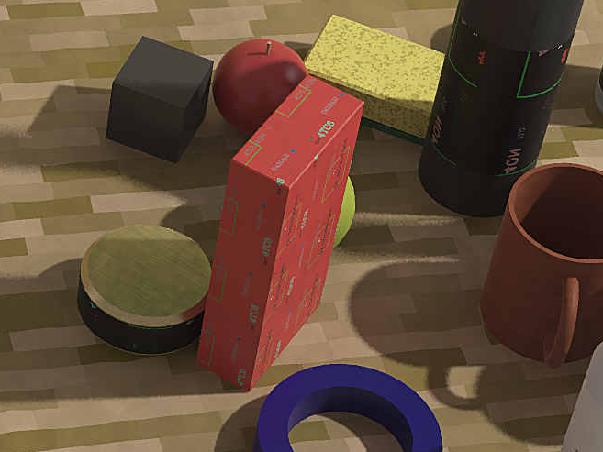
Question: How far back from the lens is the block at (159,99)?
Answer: 171 centimeters

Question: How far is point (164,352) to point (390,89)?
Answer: 27 centimeters

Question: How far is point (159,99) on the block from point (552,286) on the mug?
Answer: 29 centimeters

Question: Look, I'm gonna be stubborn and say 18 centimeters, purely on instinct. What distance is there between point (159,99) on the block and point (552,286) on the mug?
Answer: 29 centimeters

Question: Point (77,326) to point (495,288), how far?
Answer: 26 centimeters

